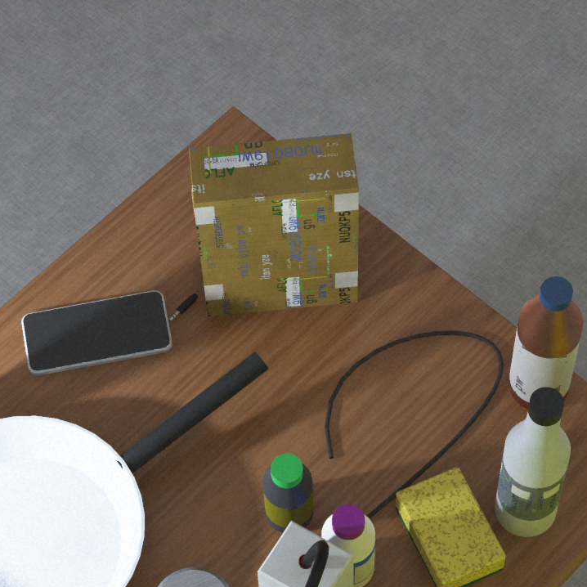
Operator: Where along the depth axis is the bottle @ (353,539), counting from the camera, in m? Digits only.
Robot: 1.78
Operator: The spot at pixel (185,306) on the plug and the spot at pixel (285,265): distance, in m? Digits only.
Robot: 0.13
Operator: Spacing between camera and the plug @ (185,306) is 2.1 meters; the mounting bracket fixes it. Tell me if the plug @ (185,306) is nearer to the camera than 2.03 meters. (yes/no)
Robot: No.
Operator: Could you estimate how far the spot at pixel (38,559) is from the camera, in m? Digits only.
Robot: 1.96
